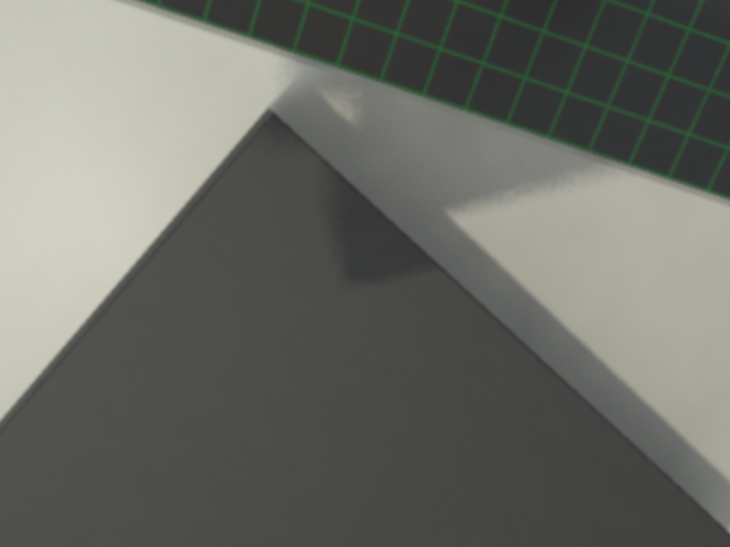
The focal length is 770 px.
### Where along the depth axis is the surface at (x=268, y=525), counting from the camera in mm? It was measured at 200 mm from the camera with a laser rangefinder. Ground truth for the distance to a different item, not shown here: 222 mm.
200 mm

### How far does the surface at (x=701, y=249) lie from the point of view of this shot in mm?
238 mm

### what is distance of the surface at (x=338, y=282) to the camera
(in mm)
187 mm

